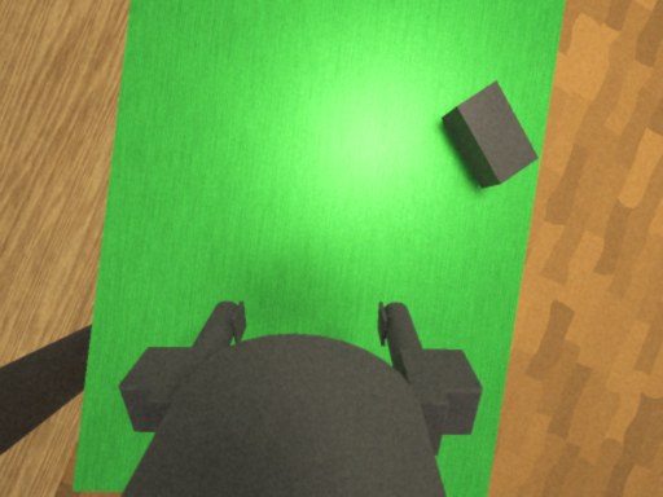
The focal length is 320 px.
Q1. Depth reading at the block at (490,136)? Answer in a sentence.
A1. Measured from the camera, the block at (490,136) is 20 cm away.

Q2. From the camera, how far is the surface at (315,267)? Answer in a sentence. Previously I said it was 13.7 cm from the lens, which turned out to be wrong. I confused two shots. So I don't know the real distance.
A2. The camera depth at the surface at (315,267) is 20.9 cm.

